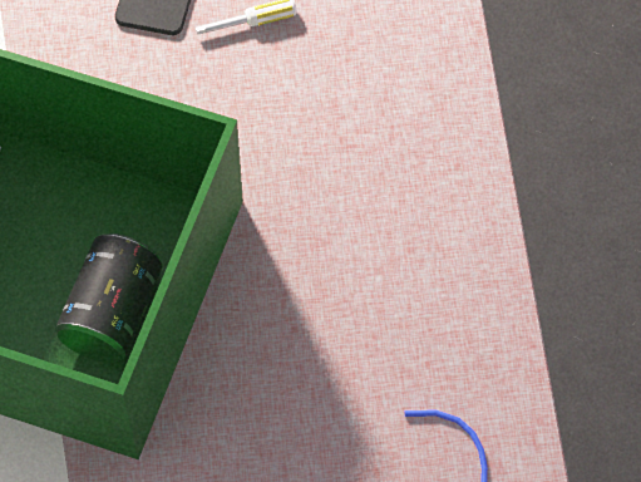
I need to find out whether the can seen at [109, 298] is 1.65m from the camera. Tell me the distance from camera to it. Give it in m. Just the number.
1.88
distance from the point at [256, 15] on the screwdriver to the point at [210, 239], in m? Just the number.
0.31
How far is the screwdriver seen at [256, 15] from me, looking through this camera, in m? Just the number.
2.09
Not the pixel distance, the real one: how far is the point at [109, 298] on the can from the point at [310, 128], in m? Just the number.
0.31
